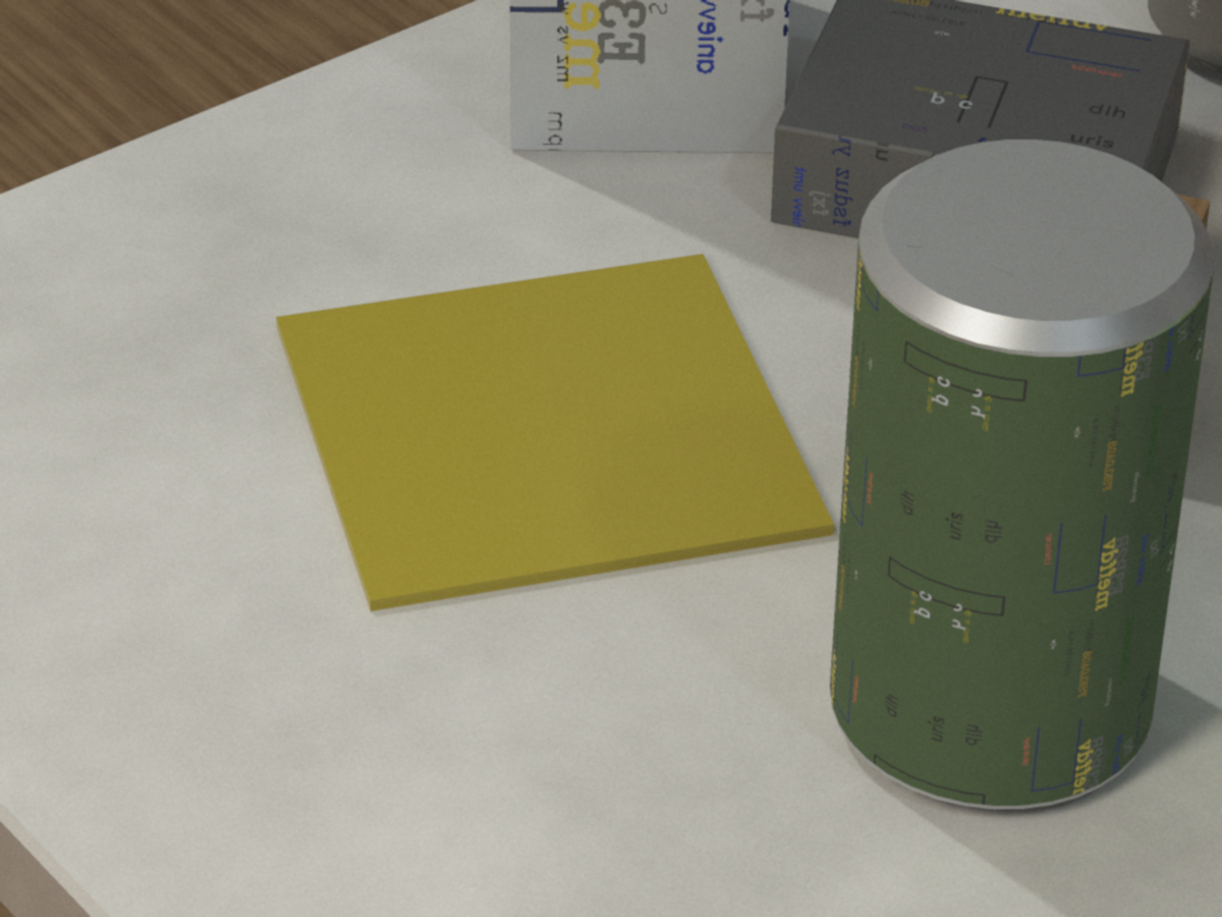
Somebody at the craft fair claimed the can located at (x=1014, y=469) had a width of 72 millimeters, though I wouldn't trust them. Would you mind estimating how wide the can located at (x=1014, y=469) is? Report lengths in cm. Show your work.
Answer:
Depth ≈ 74.1 cm
Endpoints: (844, 455), (1182, 493)
Size in pixels = √((1182 - 844)² + (493 - 455)²) = 340 px
Focal length ≈ 3870 px
Actual size = depth · size in pixels / focal length = 74.1 · 340 / 3870 = 6.5 cm
